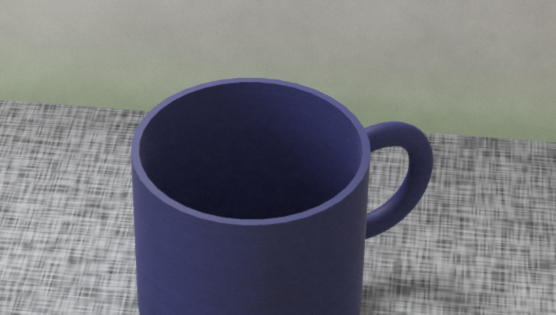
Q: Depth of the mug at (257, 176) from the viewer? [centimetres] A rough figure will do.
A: 72 centimeters
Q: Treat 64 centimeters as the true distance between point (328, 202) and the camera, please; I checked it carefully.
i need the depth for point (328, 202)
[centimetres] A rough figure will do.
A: 64 centimeters
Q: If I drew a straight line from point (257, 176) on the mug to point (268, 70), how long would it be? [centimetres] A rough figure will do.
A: 12 centimeters
